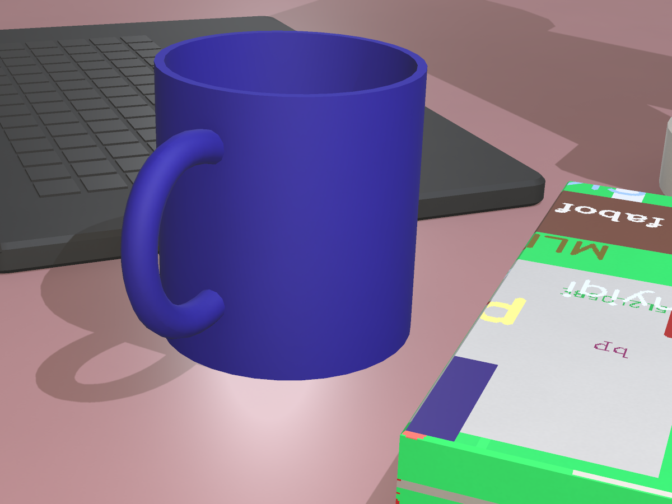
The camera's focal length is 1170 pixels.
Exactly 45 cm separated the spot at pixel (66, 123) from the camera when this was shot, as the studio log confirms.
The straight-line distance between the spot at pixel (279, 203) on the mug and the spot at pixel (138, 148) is 16.2 cm.
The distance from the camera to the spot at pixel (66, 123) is 45 cm.
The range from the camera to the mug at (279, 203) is 27.3 cm.
